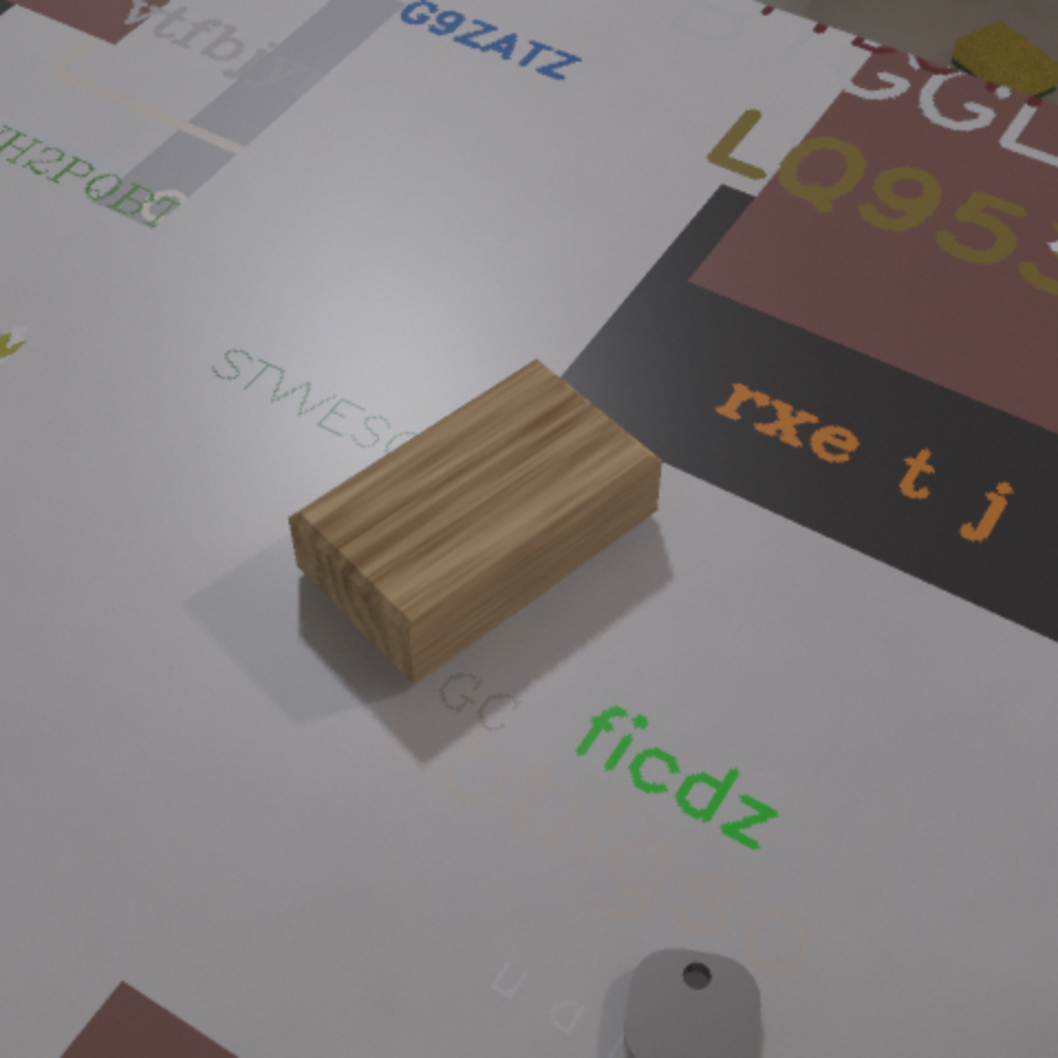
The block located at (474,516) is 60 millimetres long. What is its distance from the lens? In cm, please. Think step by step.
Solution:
Actual span = 6.0 cm (your figure)
Endpoints: (339, 609), (606, 418)
Span in pixels = sqrt((606 - 339)^2 + (609 - 418)^2) = 328 px
Focal length ≈ 1650 px
Depth = focal length * actual span / span in pixels = 1650 * 6.0 / 328 = 30.2 cm
